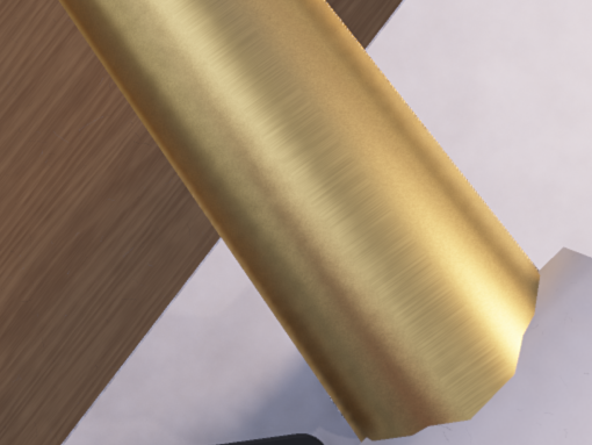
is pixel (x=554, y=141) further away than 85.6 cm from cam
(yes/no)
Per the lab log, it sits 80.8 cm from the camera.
No
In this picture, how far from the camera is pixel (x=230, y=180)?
The depth is 27.3 cm.
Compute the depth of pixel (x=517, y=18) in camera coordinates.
80.9 cm.
